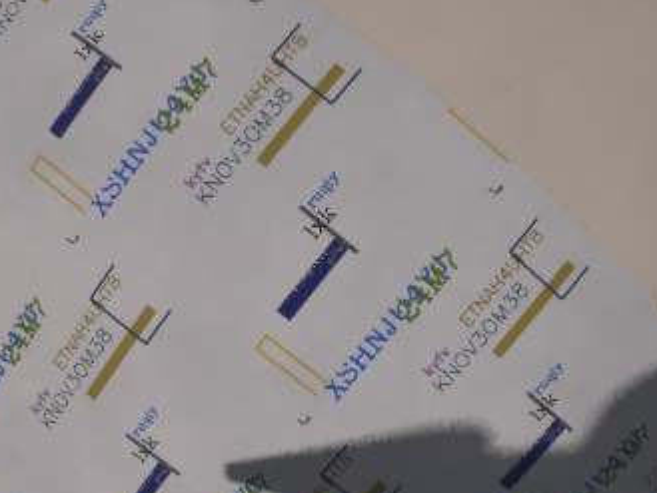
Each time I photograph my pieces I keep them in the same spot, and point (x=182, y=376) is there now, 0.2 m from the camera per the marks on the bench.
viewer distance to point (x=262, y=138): 0.19 m
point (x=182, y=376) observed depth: 0.2 m
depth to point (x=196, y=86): 0.19 m
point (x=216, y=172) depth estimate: 0.2 m
